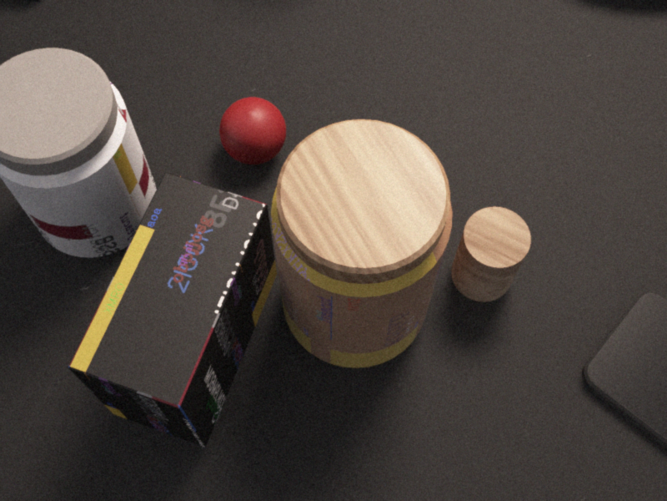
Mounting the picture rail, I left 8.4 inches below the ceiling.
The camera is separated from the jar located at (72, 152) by 16 inches.
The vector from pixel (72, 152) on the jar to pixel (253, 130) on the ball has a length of 5 inches.
